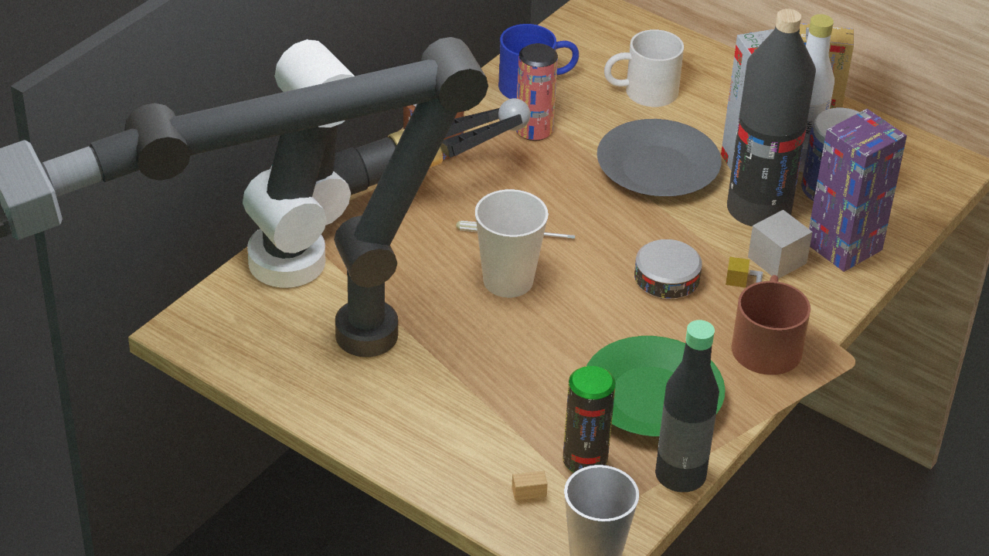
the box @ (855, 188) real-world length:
0.21 meters
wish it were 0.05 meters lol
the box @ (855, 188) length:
0.21 meters
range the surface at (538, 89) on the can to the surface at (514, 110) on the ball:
0.1 meters
